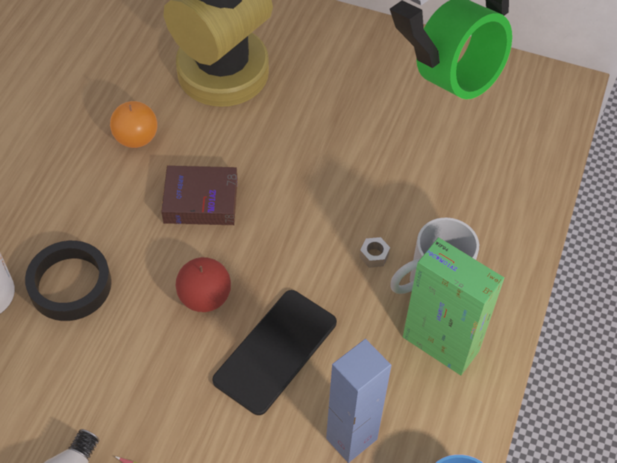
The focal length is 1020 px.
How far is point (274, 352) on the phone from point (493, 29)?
Around 437 mm, point to point.
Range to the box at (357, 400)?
It's 975 mm away.
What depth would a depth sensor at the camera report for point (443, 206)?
About 1307 mm.
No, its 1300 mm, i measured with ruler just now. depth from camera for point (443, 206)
The depth is 1300 mm.
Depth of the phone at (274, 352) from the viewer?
1173 mm from the camera.
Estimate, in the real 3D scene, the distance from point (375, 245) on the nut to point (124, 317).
316 mm
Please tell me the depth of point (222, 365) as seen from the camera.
It's 1164 mm away.
